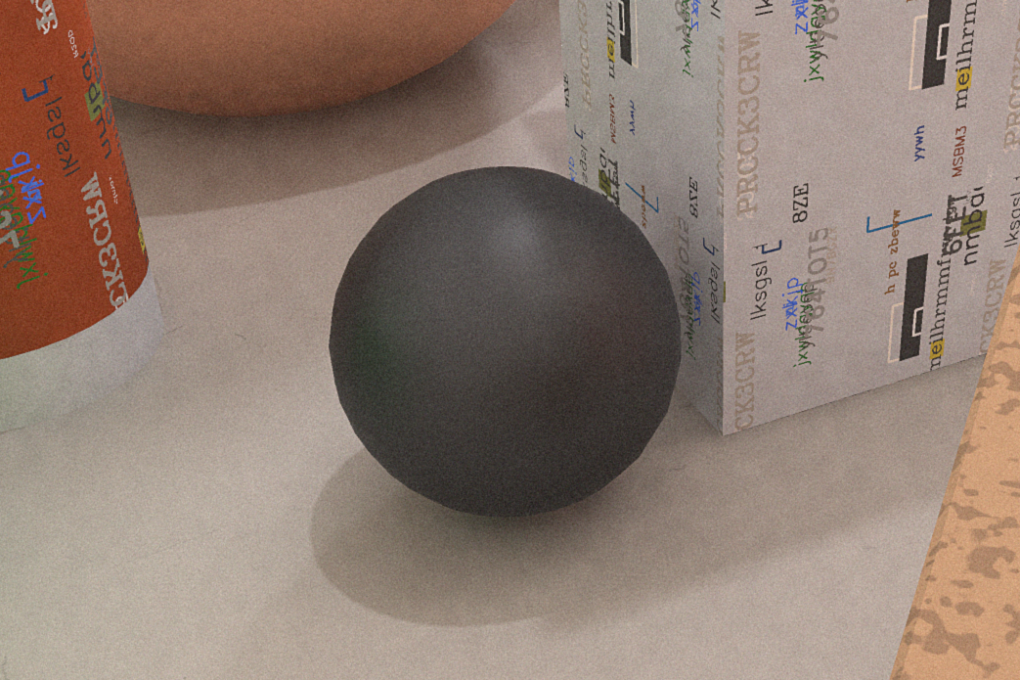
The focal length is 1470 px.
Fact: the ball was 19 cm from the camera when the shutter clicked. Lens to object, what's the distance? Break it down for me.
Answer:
Depth ≈ 19.0 cm (given)
So the depth is 19.0 cm.
